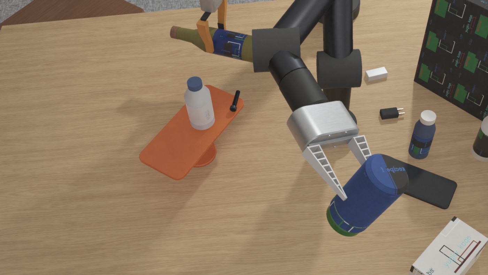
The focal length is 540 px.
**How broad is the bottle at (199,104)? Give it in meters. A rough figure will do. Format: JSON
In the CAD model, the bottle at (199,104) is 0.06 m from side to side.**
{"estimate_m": 0.06}

